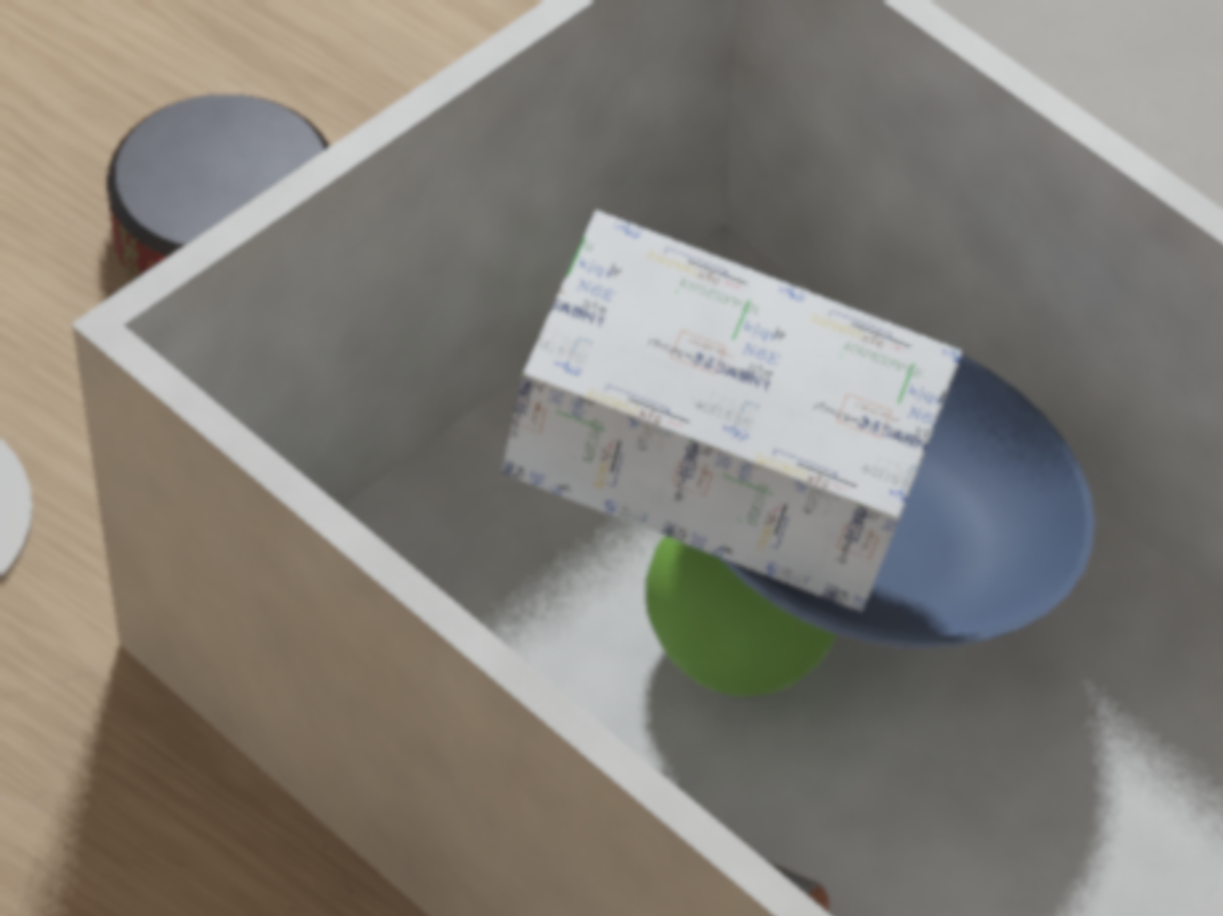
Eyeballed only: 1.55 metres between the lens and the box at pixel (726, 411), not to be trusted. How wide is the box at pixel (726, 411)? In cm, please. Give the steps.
Distance from the camera ≈ 124.5 cm
Opposite edges: (540, 338), (911, 481)
Size in the image = √((911 − 540)² + (481 − 338)²) = 398 px
Focal length ≈ 4020 px
Physical size = distance from the camera × size in the image / focal length = 124.5 × 398 / 4020 = 12.3 cm
